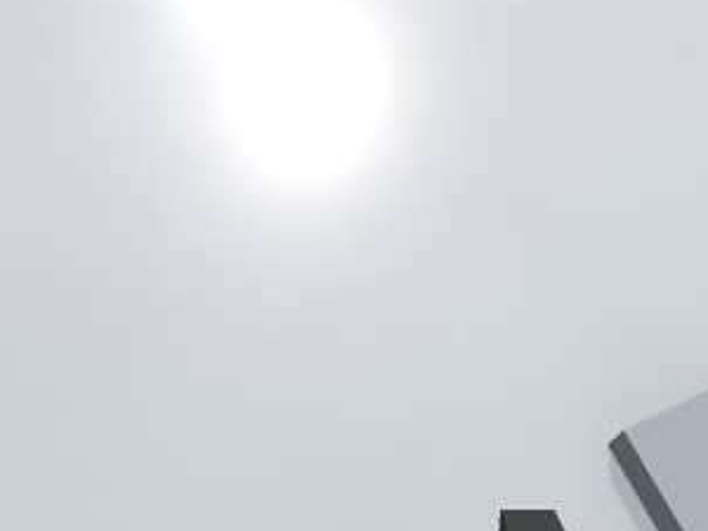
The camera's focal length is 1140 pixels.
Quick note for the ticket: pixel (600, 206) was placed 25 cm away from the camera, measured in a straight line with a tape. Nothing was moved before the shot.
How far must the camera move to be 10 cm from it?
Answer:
That would be 15 cm.
